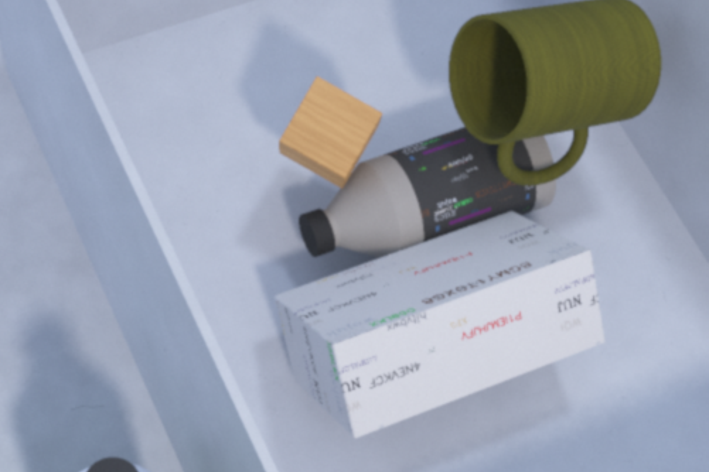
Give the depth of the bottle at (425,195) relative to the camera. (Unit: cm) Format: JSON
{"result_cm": 102.5}

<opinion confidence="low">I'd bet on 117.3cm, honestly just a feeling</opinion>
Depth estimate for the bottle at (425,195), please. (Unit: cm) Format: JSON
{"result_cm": 102.5}

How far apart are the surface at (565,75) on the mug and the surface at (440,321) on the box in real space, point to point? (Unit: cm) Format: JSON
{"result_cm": 17.2}

